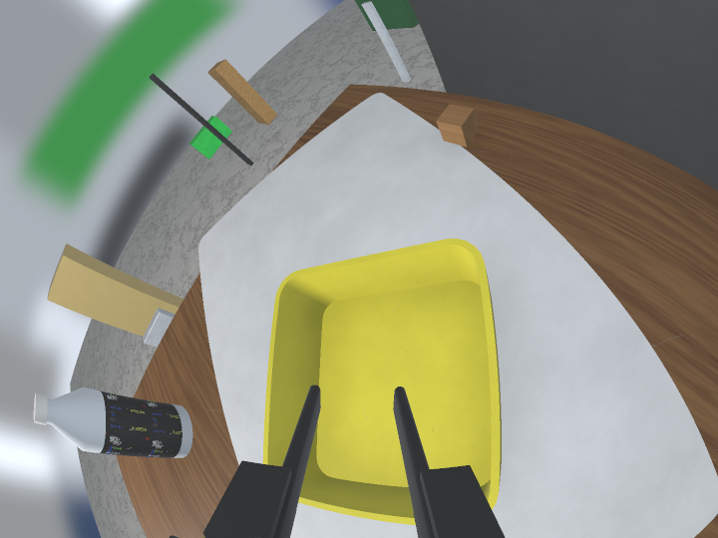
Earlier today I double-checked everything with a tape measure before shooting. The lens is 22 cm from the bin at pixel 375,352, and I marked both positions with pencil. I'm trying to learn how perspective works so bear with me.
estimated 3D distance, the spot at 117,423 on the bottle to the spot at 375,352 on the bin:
26.7 cm
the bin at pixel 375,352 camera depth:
22 cm
